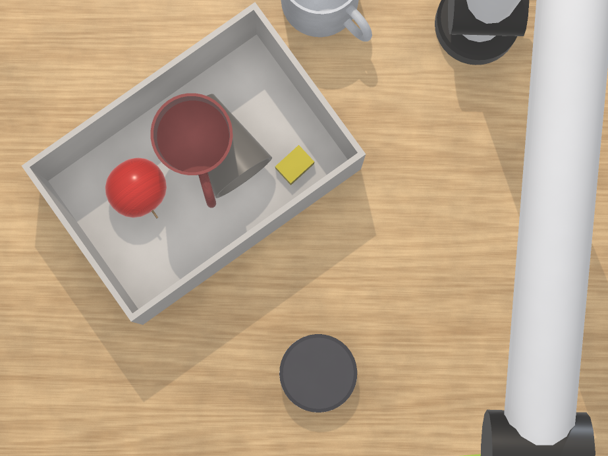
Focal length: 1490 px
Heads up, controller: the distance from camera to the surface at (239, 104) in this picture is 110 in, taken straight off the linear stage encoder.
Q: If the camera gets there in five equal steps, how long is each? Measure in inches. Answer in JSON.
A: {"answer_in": 22}
